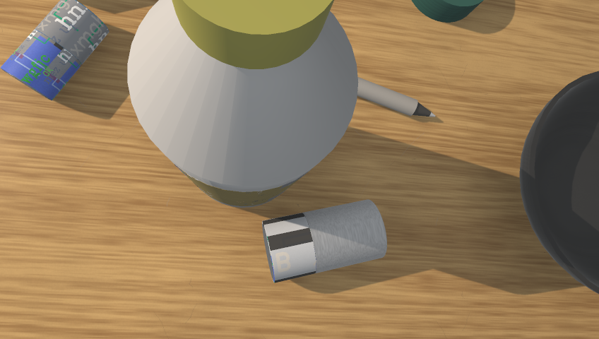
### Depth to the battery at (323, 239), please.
about 186 millimeters

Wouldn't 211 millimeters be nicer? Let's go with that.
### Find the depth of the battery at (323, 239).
about 186 millimeters

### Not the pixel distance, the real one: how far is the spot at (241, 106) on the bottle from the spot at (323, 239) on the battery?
about 118 millimeters

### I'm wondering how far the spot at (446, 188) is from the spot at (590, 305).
about 121 millimeters

